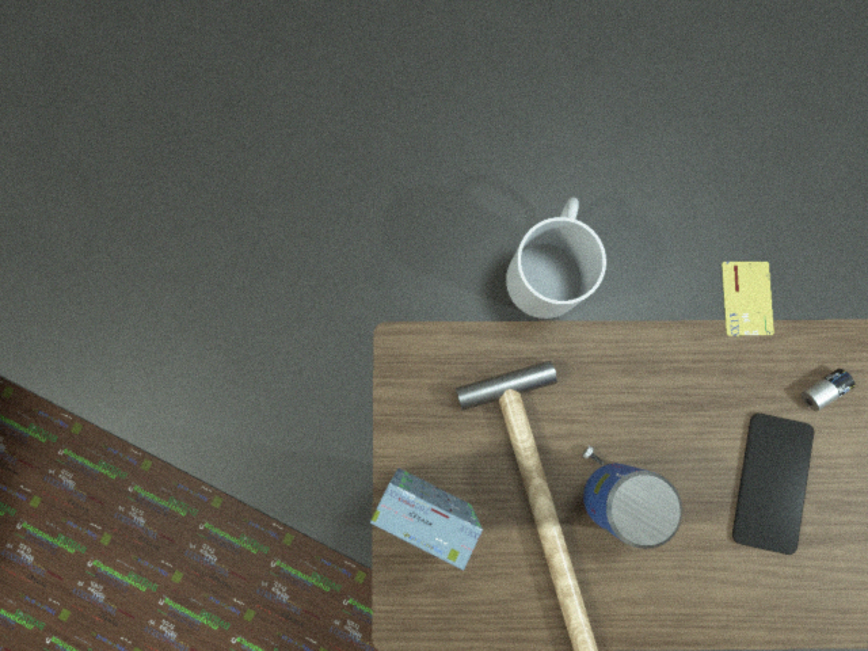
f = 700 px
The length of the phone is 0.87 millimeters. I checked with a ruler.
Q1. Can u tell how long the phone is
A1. 0.87 millimeters can't be right. It looks like about 145 millimeters.

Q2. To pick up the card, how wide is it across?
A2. 53 millimeters

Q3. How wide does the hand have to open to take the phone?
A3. 72 millimeters

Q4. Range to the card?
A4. 814 millimeters

